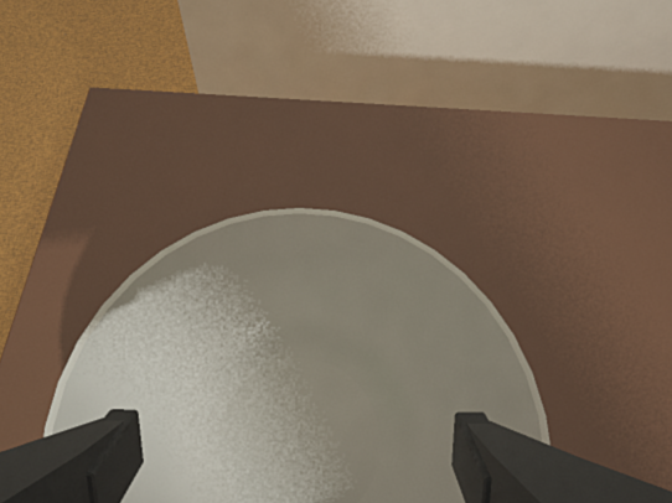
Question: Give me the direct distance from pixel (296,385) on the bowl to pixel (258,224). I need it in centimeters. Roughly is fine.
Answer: About 9 cm.

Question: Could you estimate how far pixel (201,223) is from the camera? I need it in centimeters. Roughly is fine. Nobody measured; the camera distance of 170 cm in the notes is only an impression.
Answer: About 29 cm.

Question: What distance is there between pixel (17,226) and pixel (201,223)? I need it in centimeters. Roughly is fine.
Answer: About 123 cm.

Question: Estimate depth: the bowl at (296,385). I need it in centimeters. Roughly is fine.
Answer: About 25 cm.

